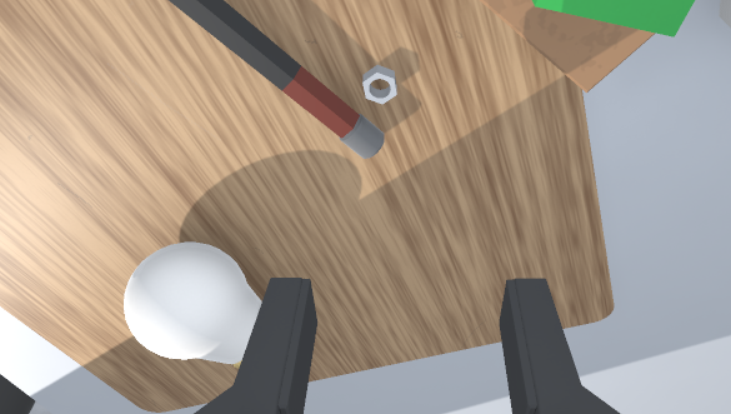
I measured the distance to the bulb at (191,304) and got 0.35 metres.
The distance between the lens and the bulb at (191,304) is 0.35 metres.
